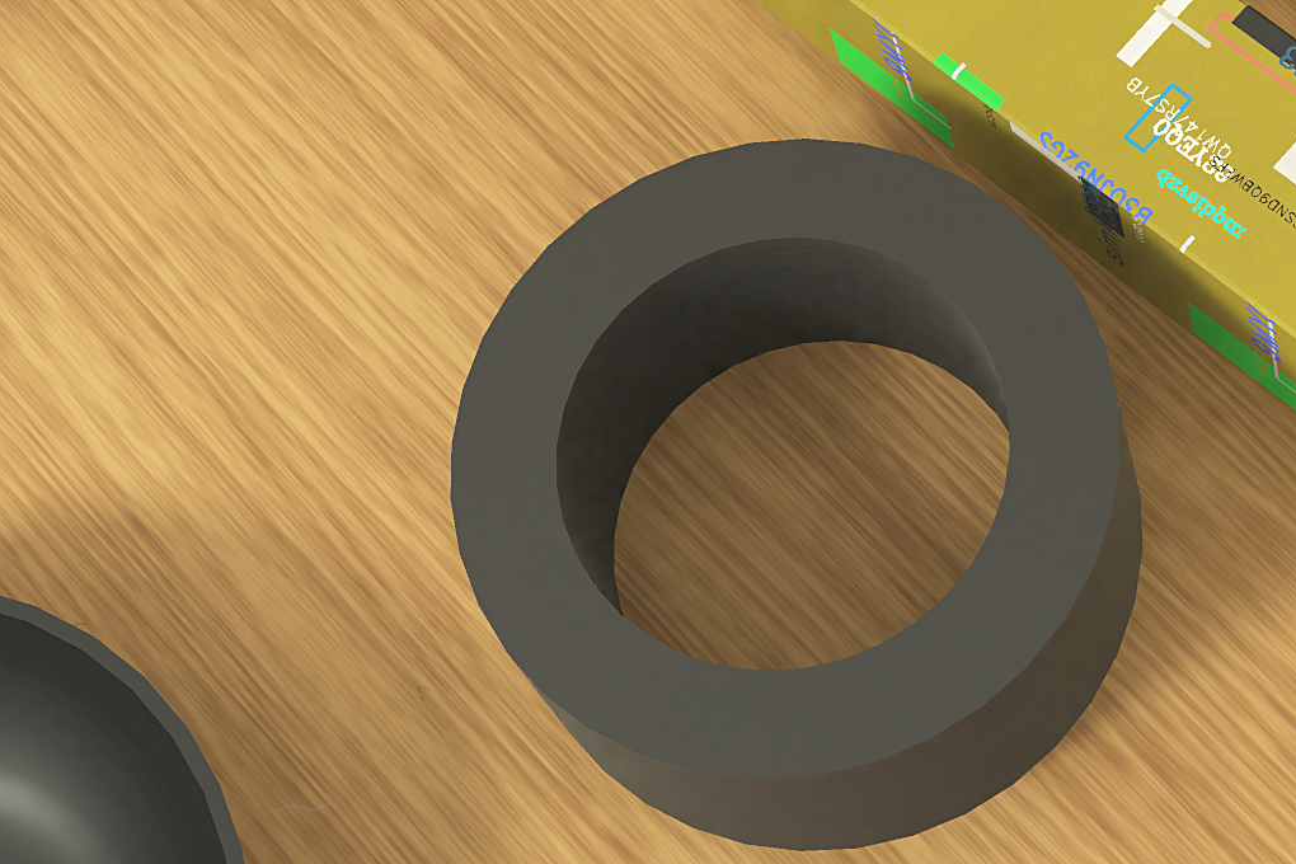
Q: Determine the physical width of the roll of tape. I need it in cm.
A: Looks like 11.1 centimetres.
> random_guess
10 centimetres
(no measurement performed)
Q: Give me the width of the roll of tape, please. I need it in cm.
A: 11.1 centimetres, roughly.
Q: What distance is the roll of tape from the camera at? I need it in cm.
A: It's about 68.9 centimetres away.
